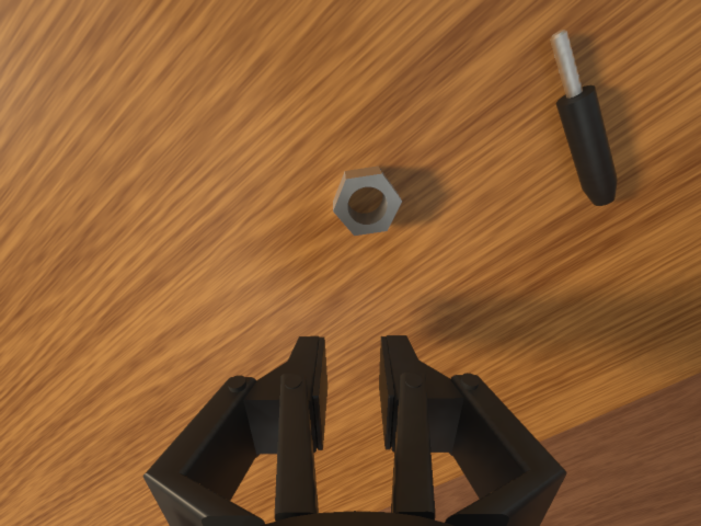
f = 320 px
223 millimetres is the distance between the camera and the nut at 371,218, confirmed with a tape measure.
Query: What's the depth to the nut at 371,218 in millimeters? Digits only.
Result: 223
